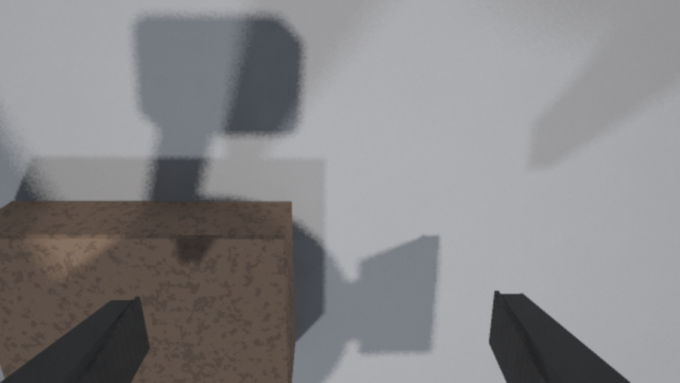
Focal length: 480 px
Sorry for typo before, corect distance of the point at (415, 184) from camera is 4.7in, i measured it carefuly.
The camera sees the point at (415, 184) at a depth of 4.7in.
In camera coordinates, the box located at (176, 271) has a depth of 4.1in.
